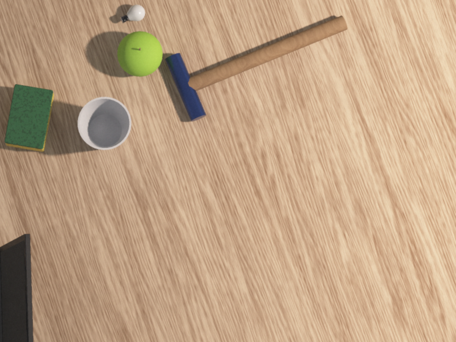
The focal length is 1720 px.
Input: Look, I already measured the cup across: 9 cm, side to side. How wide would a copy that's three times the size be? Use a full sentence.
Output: That comes to 27 cm.
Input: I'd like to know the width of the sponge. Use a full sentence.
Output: The true width of the sponge is 7 cm.
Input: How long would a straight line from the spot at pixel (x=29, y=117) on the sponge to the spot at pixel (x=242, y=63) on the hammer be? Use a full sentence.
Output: The direct distance between the spot at pixel (x=29, y=117) on the sponge and the spot at pixel (x=242, y=63) on the hammer works out to 38 cm.
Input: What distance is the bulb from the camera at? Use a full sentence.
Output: Along the camera's viewing axis, the bulb is 296 cm out.
